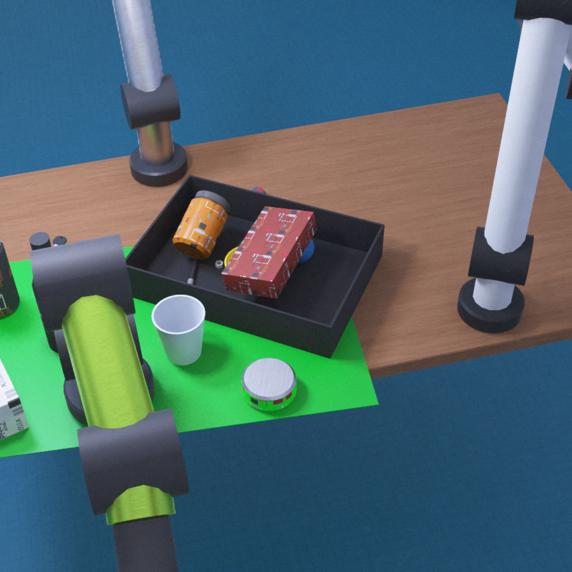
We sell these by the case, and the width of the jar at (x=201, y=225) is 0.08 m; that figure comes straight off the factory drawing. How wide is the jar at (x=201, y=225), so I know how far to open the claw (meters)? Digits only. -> 0.08
